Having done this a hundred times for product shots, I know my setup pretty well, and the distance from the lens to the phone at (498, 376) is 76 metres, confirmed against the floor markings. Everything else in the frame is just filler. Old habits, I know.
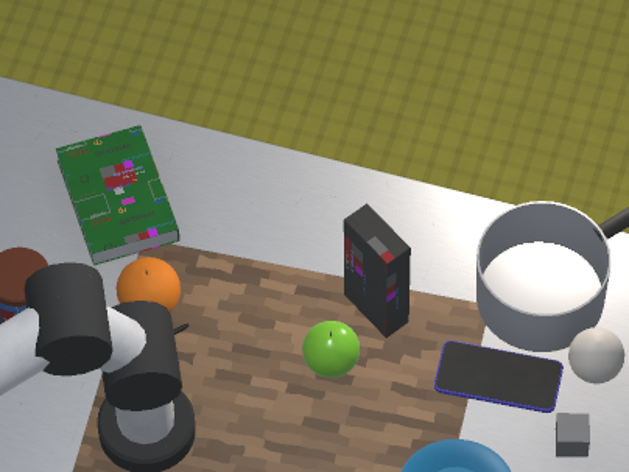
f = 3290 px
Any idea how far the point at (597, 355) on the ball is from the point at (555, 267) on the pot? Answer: roughly 0.18 metres
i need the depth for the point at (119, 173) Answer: roughly 4.29 metres
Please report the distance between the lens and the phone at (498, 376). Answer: That 76 metres doesn't fit this picture. I'd estimate 4.15 metres.
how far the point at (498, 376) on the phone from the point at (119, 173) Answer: roughly 0.57 metres
